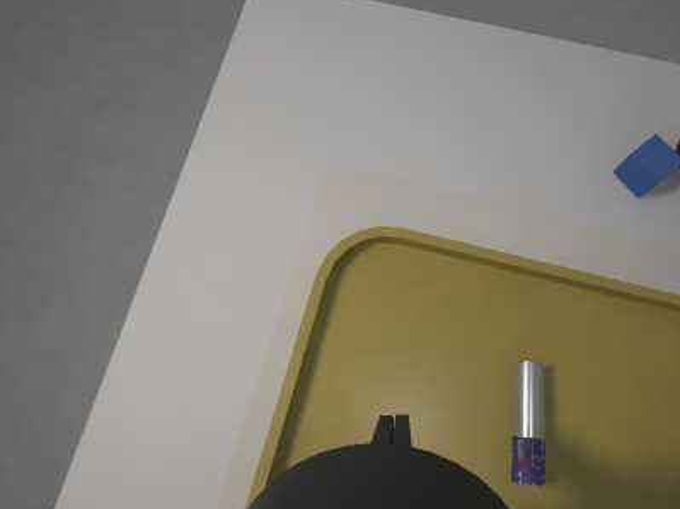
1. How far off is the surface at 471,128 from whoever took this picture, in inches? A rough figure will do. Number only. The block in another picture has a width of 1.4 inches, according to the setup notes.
14
